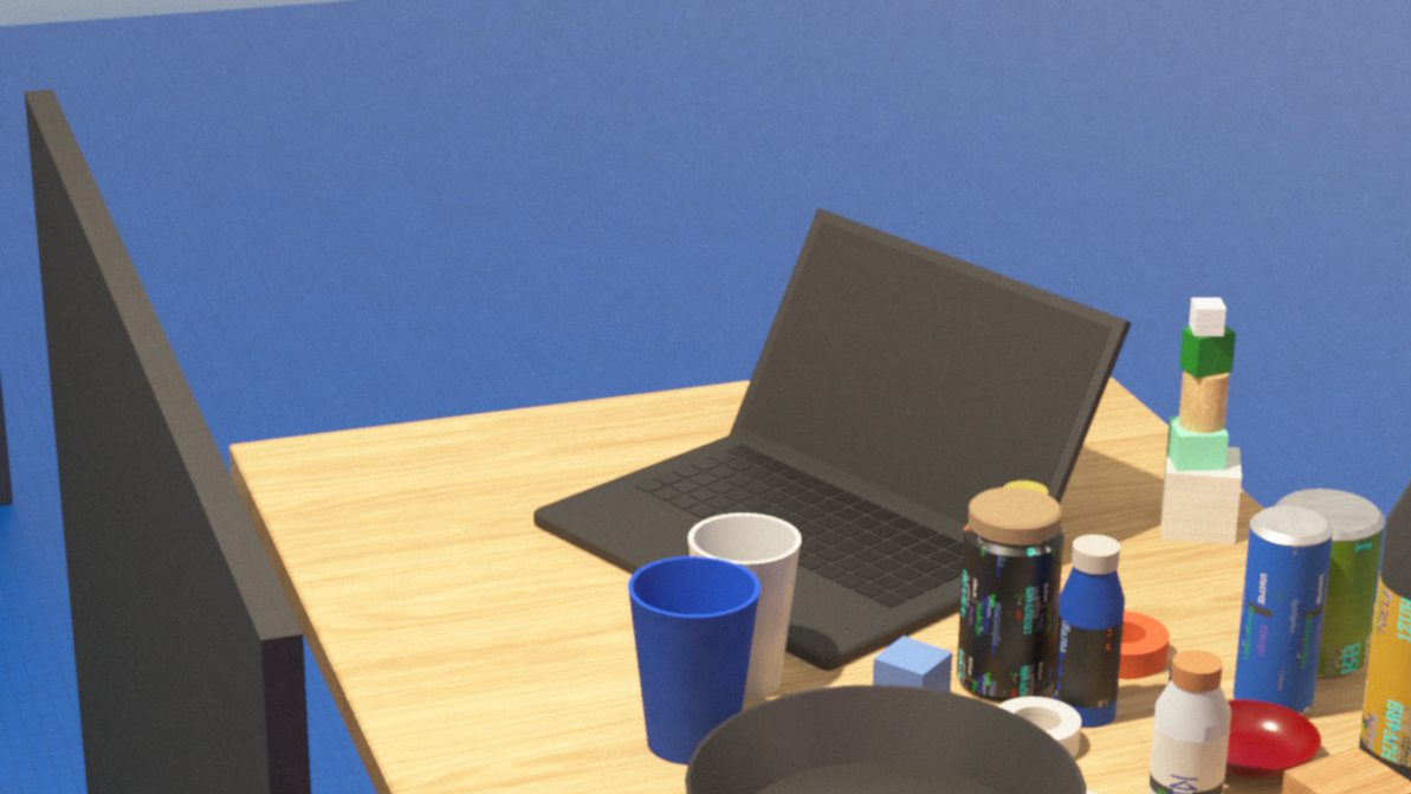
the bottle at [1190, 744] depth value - 1.76 metres
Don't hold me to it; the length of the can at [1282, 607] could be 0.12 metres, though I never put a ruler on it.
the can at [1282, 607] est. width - 0.05 metres
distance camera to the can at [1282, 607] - 1.88 metres
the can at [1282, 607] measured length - 0.13 metres
